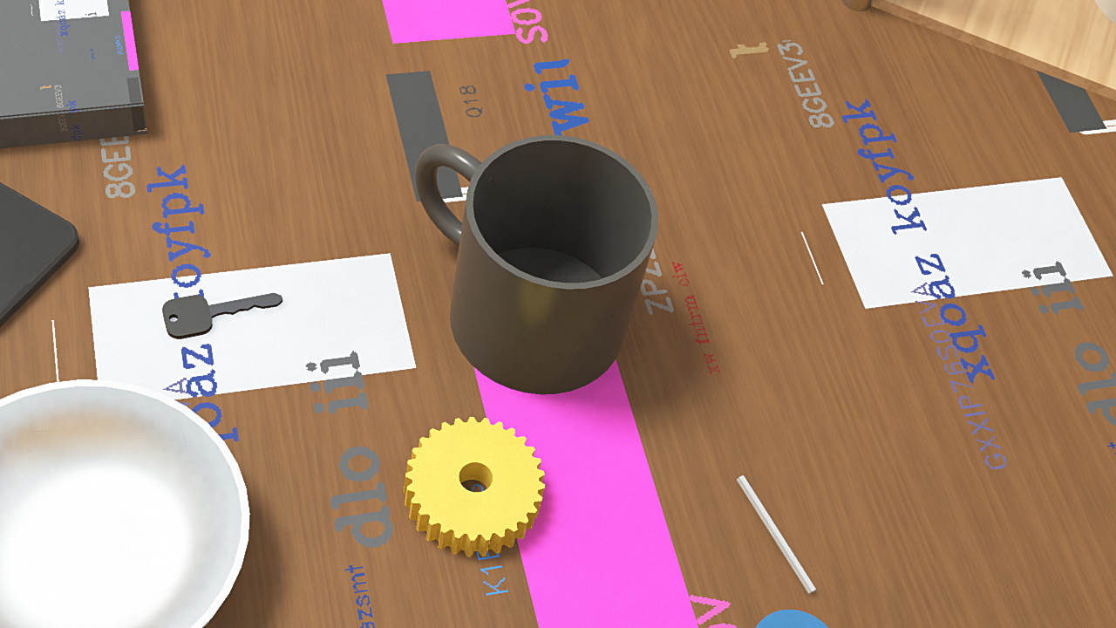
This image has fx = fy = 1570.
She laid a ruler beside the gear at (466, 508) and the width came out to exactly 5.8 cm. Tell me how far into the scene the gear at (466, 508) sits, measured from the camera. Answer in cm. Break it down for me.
Actual size ~ 5.8 cm (from the question)
Opposite edges: (405, 476), (541, 497)
Apparent size = sqrt((541 - 405)**2 + (497 - 476)**2) = 138 px
Depth = focal length * actual size / apparent size = 1570 * 5.8 / 138 = 66.0 cm
